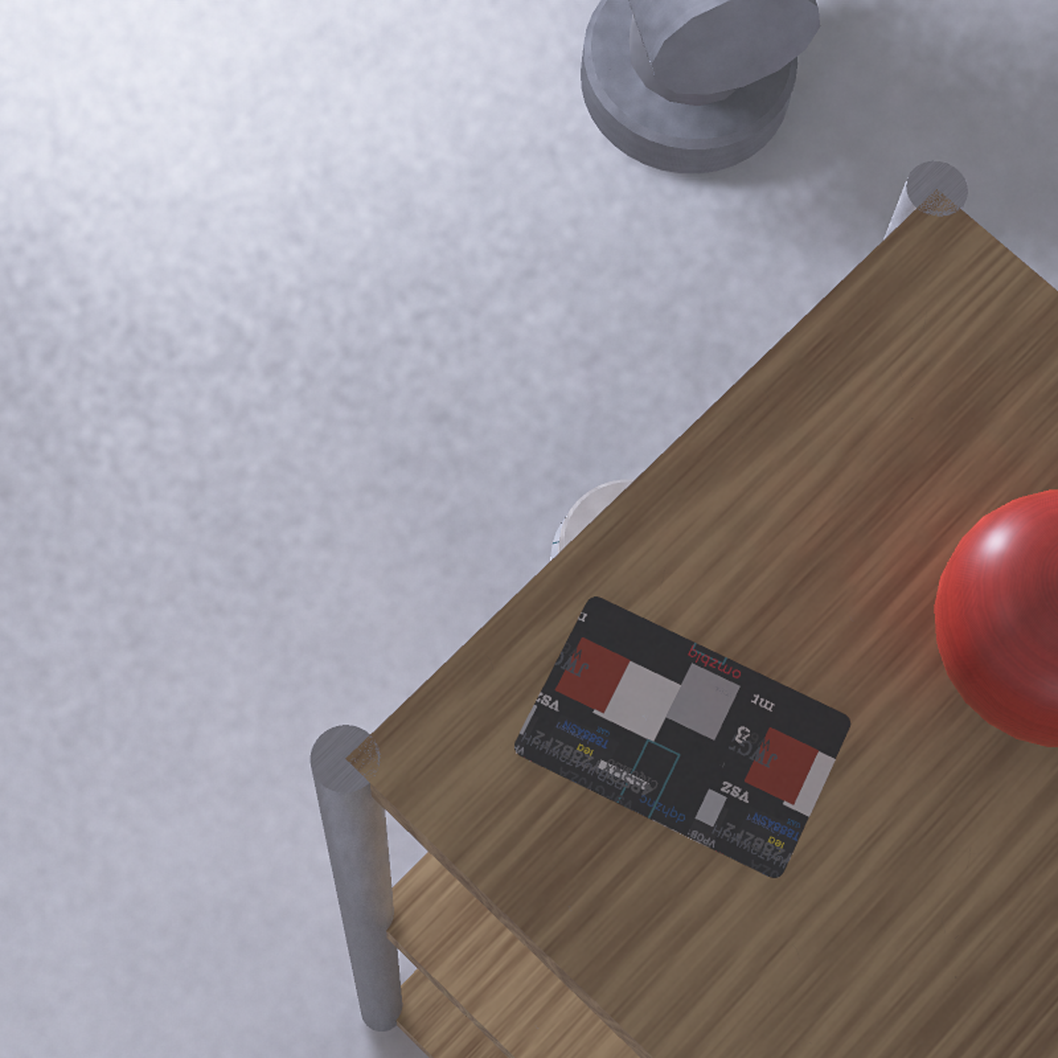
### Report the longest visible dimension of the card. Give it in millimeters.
~86 millimeters

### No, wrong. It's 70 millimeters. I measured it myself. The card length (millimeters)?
70 millimeters

